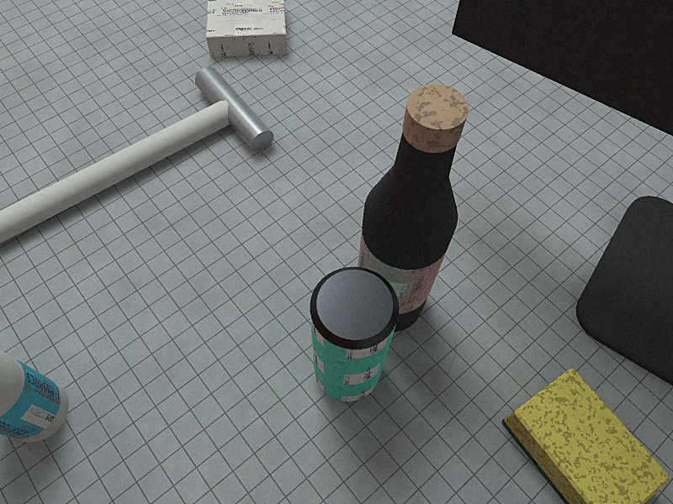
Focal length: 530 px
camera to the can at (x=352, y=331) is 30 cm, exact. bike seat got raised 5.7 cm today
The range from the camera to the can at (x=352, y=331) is 30 cm.
